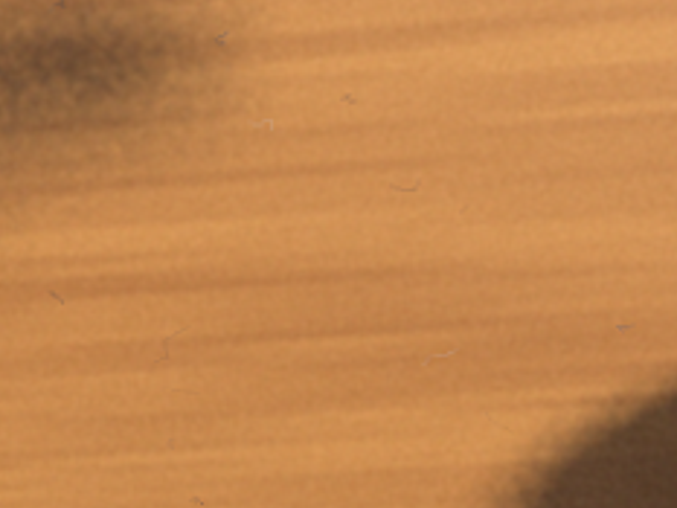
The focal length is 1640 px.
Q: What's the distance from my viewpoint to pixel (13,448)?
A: 21.6 centimetres.
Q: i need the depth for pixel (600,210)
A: 19.7 centimetres.
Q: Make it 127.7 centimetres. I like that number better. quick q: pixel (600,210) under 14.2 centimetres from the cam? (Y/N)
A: N.
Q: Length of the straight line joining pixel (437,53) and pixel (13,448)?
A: 7.9 centimetres.
